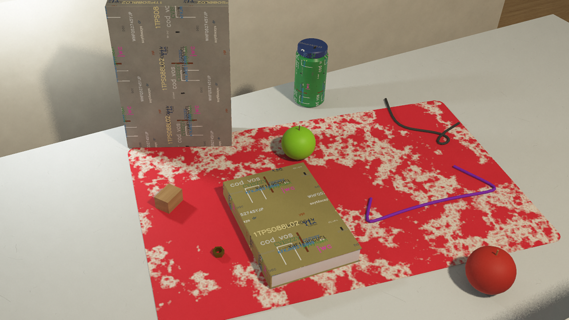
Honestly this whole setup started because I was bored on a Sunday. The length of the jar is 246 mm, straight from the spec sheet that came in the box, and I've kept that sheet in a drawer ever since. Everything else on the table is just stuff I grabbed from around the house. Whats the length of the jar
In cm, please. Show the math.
Real size = 24.6 cm (from the question)
No estimate is needed, so the answer is 24.6 cm.
